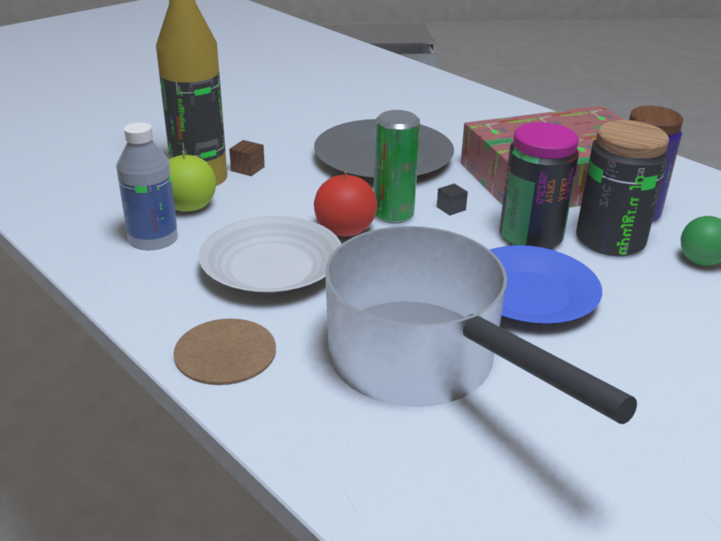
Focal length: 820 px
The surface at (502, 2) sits 449.2 cm from the camera.
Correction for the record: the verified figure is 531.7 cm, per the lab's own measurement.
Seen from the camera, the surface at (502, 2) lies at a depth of 531.7 cm.
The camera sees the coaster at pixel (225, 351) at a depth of 95.6 cm.
